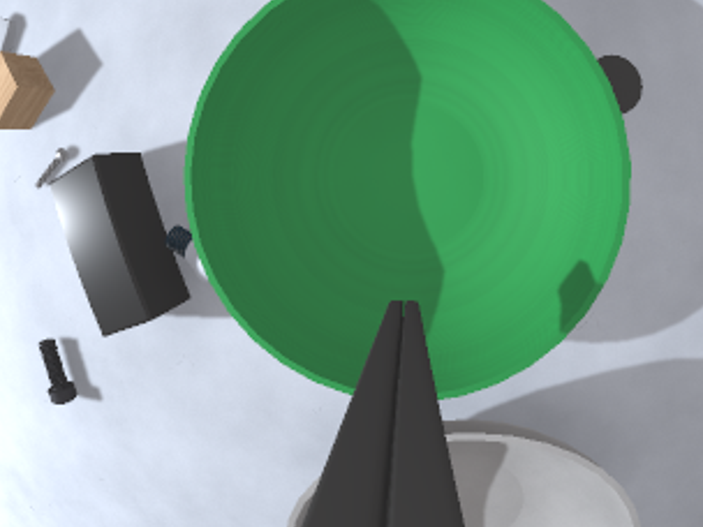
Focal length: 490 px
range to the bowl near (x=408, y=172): 19.4 centimetres
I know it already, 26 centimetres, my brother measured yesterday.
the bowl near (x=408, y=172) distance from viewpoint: 26 centimetres
